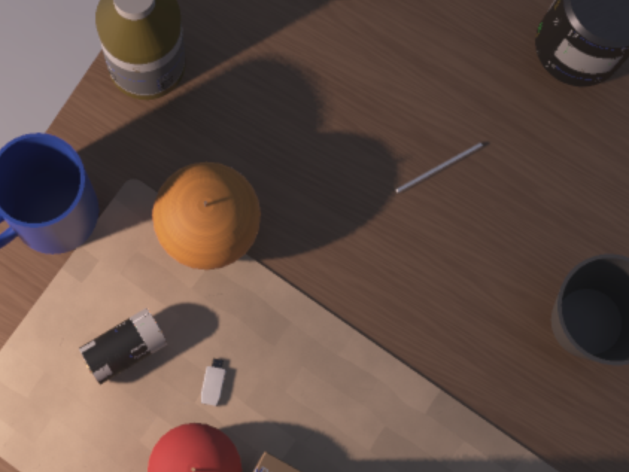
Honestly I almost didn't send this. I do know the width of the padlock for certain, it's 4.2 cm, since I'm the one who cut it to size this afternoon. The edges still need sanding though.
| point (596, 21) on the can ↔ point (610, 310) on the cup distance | 23.1 cm |
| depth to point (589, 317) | 111 cm |
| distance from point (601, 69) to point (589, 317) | 19.7 cm |
